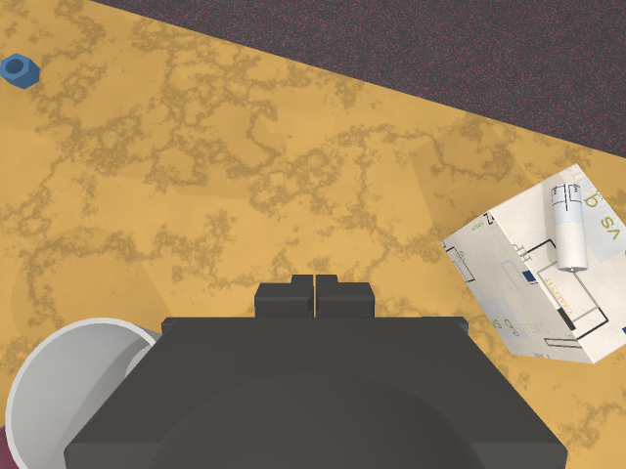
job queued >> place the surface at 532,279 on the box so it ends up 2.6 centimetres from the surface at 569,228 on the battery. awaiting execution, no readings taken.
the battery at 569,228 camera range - 20.3 centimetres.
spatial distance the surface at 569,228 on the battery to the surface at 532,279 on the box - 3.5 centimetres.
